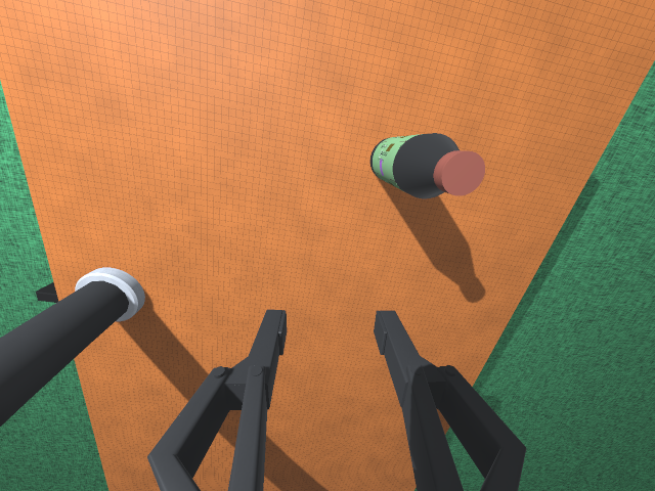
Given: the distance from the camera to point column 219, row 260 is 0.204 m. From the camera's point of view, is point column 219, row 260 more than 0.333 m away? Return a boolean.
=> False
